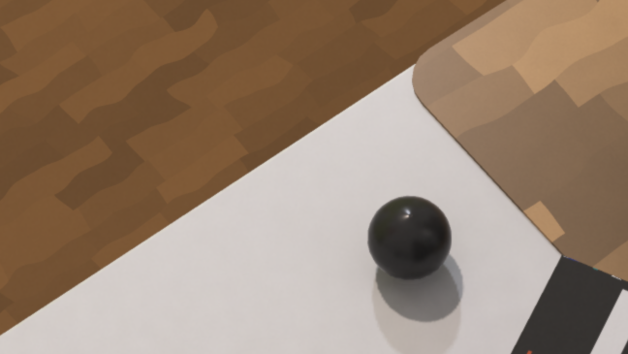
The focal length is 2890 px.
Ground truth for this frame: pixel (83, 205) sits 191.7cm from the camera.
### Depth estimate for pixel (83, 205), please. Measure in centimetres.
191.7cm

